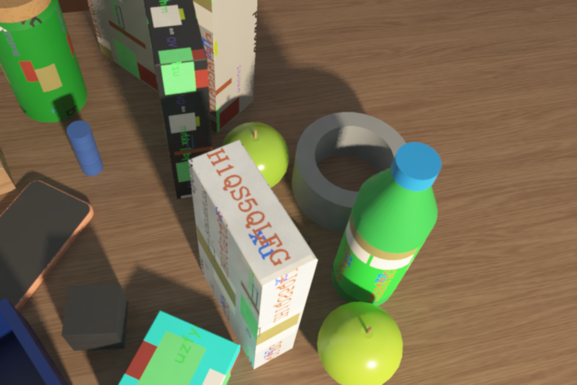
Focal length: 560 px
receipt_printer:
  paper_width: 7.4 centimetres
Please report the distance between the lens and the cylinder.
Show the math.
True size ≈ 2.0 cm
Edge pixels: (74, 152), (96, 144)
Size in pixels = √((96 - 74)² + (152 - 144)²) = 23 px
Depth = focal length × true size / size in pixels = 560 × 2.0 / 23 = 48.7 cm
